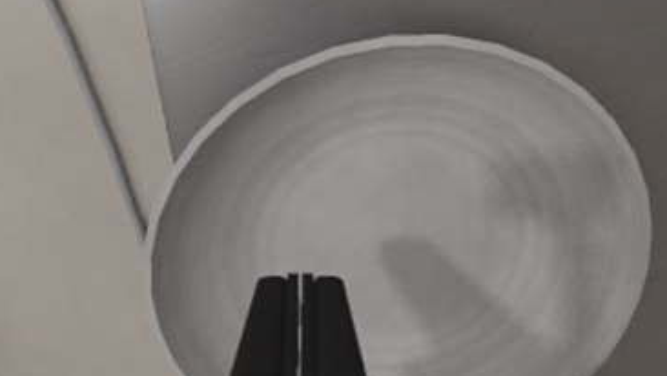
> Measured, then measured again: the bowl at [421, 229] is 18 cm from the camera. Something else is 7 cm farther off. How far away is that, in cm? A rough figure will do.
25 cm
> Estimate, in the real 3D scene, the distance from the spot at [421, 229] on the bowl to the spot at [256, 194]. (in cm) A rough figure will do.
approx. 5 cm
